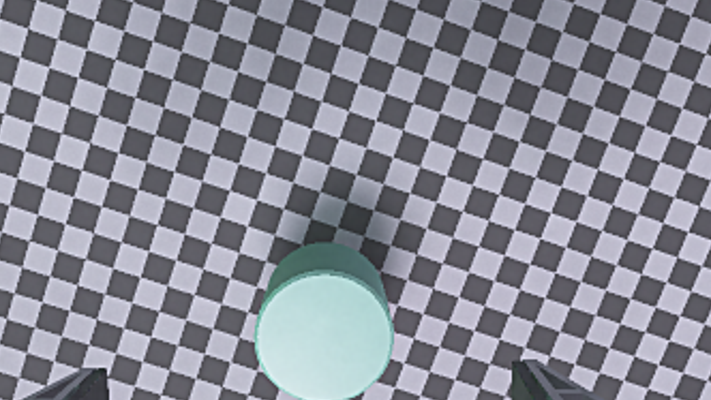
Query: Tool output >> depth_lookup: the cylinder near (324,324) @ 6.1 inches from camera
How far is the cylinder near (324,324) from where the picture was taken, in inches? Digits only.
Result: 6.1
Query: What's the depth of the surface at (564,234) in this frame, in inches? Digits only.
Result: 7.2
